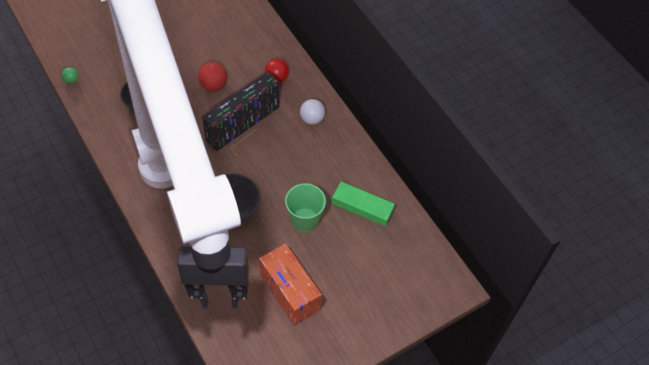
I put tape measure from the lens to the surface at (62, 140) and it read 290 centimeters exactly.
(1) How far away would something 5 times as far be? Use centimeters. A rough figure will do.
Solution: 1450 centimeters
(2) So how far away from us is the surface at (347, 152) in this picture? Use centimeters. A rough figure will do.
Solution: 192 centimeters
